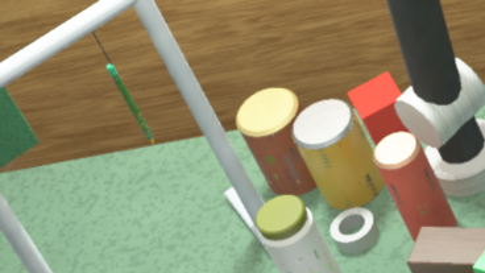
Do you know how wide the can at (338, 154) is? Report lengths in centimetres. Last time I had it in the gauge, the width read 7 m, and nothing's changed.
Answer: That 7 m doesn't fit this picture. I'd estimate 7 cm.
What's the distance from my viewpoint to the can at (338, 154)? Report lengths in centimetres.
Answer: approx. 296 cm
